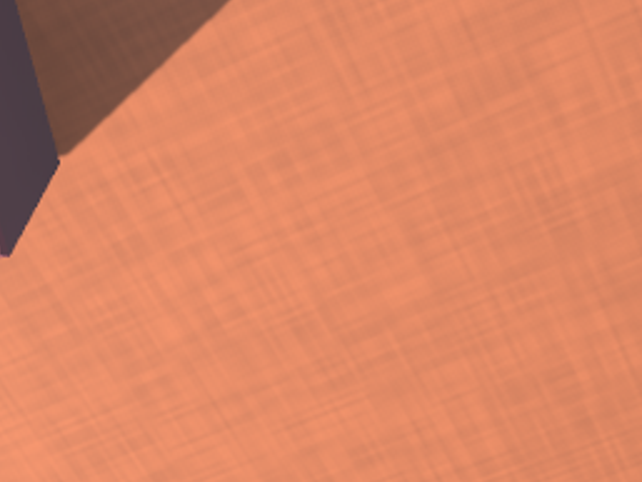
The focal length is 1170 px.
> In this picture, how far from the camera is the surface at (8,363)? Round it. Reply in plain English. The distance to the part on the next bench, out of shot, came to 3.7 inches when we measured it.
Somewhere near 8 inches.
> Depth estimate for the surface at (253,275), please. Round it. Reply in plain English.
The camera is 7 inches from the surface at (253,275).
